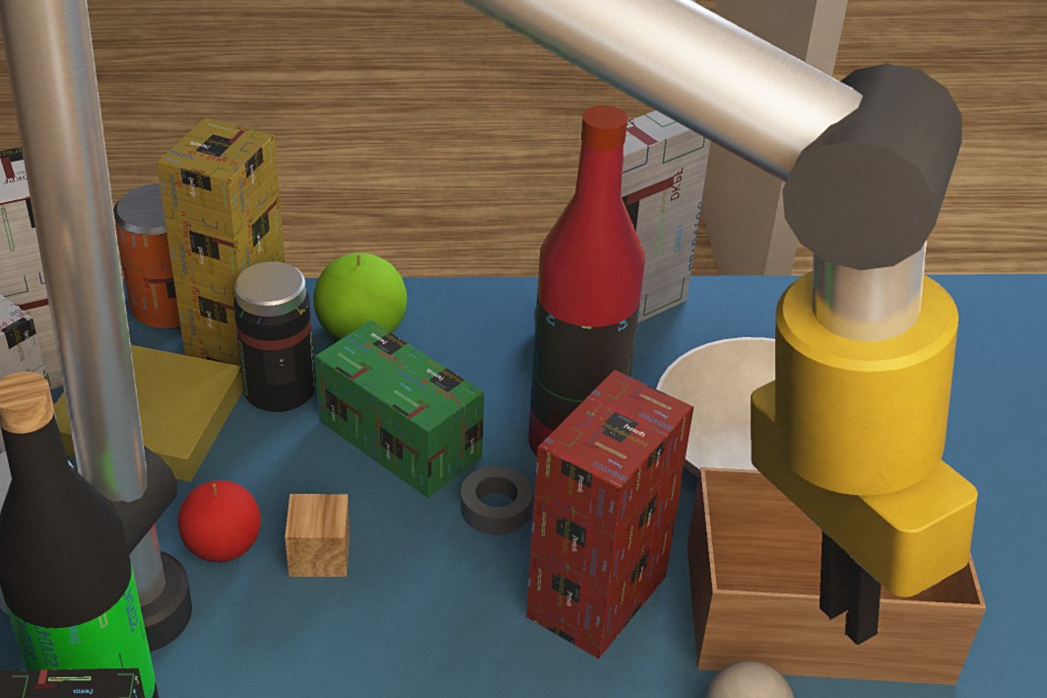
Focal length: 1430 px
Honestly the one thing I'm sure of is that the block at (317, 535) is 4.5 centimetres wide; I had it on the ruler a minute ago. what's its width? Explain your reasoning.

Physical size = 4.5 cm (from the question)
Answer: 4.5 cm
